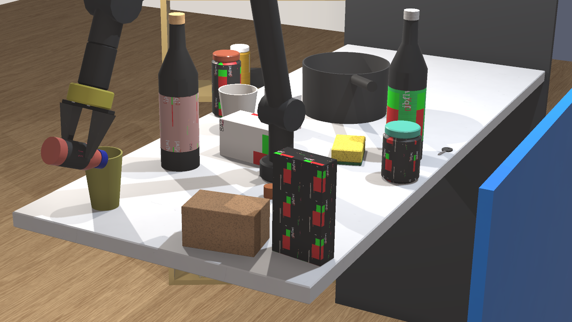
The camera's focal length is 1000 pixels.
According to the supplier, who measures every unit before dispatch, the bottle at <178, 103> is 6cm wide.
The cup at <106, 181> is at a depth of 139cm.
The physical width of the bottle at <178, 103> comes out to 6cm.
